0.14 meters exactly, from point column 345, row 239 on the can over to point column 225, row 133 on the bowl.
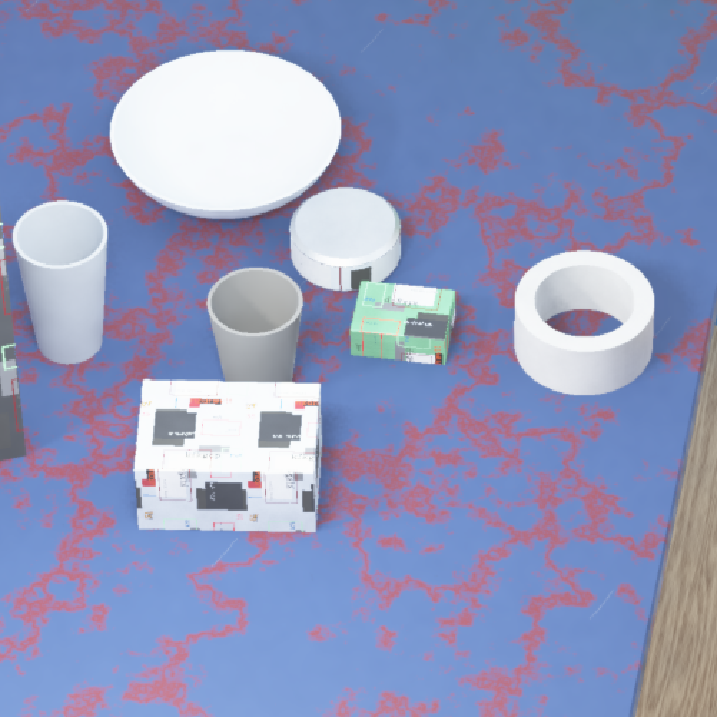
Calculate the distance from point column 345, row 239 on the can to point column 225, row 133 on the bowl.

0.14 meters

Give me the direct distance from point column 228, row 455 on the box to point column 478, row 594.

approximately 0.16 meters

